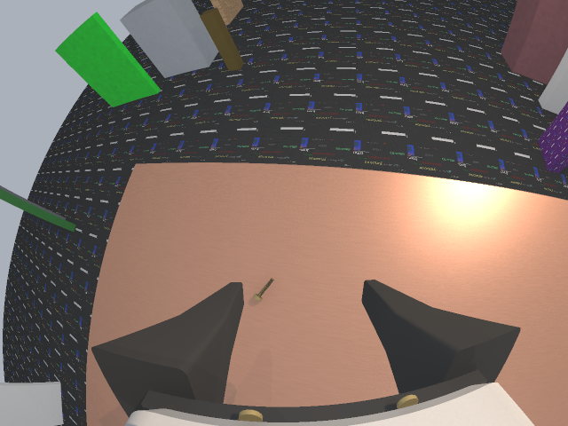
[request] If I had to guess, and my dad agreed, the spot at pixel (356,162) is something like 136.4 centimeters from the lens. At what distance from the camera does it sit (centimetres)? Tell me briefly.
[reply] The spot at pixel (356,162) sits 120.4 centimeters from the camera.
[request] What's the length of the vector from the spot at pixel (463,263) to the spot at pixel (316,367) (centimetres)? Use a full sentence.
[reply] Taking depth into account, the spot at pixel (463,263) and the spot at pixel (316,367) are 18.5 centimeters apart.
